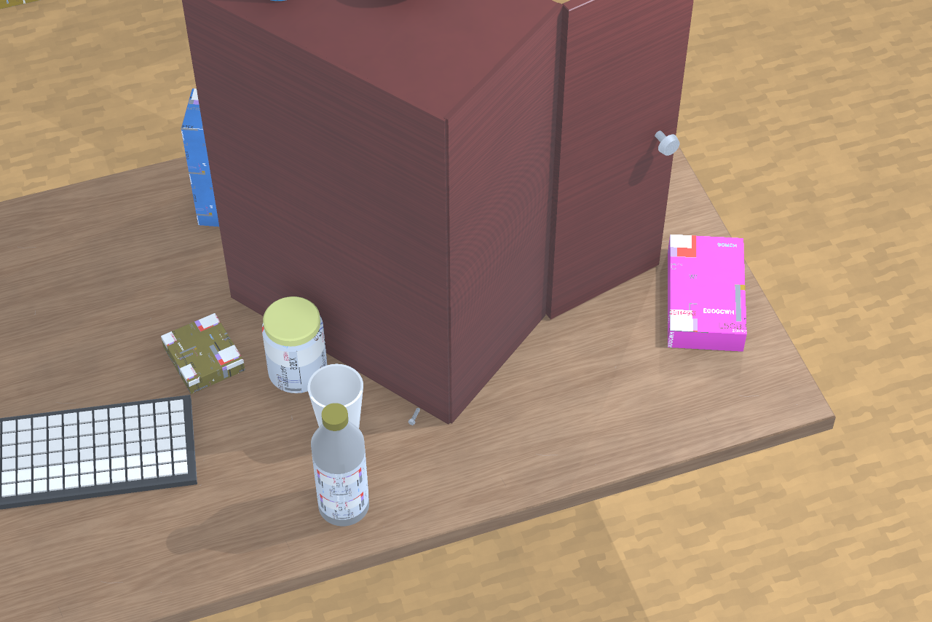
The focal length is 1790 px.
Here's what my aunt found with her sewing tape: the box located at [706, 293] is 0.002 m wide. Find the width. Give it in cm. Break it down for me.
0.002 m can't be right, so I'll go by the picture.
Depth ≈ 233.7 cm
Edges: (668, 293), (745, 293)
Span in the image = 745 - 668 = 77 px
Physical span = depth * span in the image / focal length = 233.7 * 77 / 1790 = 10.1 cm
